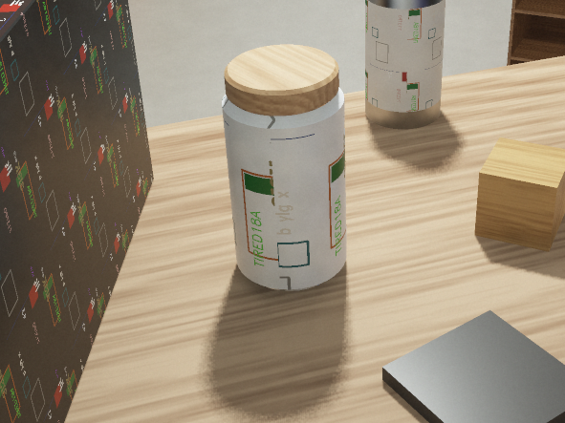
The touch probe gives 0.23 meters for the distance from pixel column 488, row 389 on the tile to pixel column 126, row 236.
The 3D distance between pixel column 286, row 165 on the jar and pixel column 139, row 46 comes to 2.47 meters.
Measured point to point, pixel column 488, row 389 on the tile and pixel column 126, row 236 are 0.23 meters apart.
